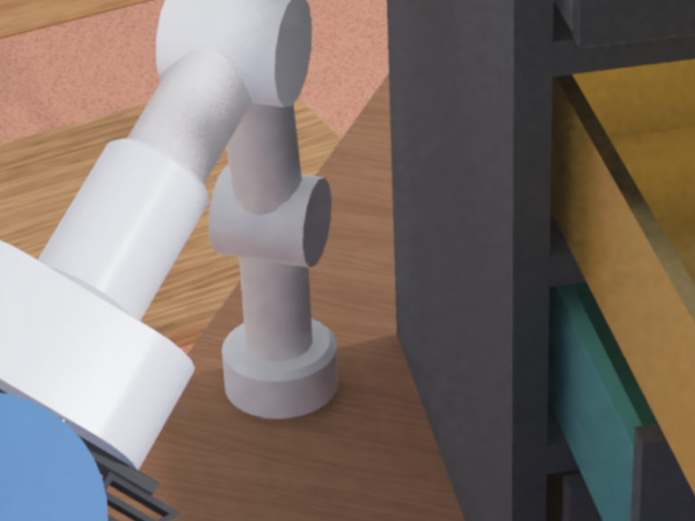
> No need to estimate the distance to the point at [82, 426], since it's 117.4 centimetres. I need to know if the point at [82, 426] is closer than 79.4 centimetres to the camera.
No
